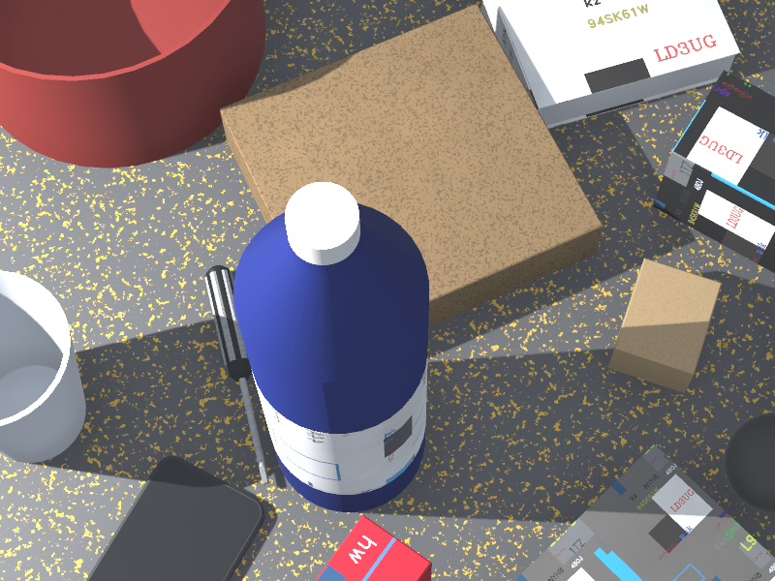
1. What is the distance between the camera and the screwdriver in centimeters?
about 92 centimeters
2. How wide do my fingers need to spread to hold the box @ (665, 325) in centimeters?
about 4.7 centimeters
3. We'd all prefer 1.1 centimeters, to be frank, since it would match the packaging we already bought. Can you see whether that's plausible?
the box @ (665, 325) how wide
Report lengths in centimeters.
about 4.7 centimeters
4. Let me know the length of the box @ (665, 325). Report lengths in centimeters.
about 6.7 centimeters
